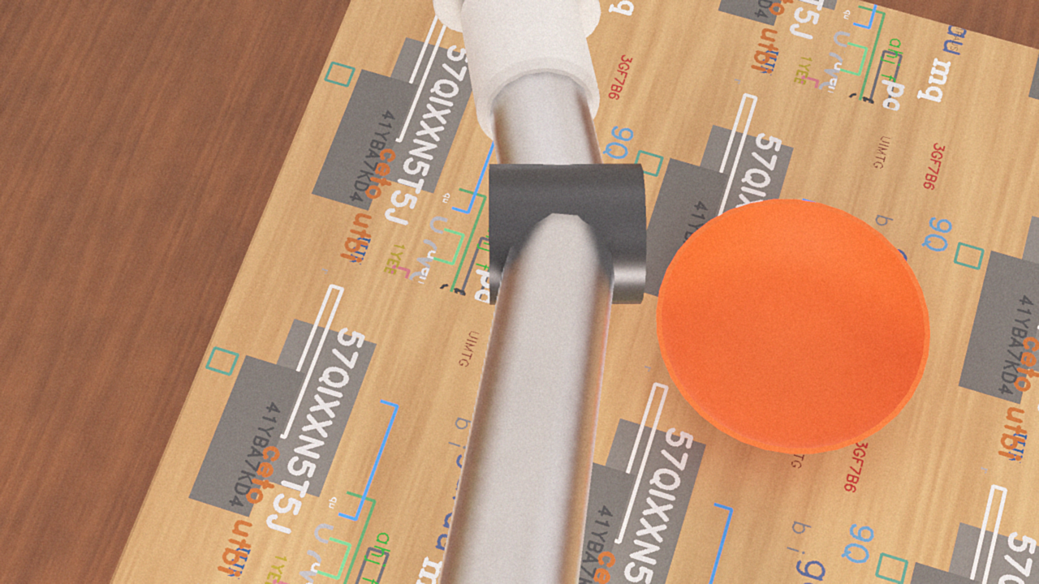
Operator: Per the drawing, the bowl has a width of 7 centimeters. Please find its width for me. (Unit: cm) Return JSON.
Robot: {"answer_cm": 7}
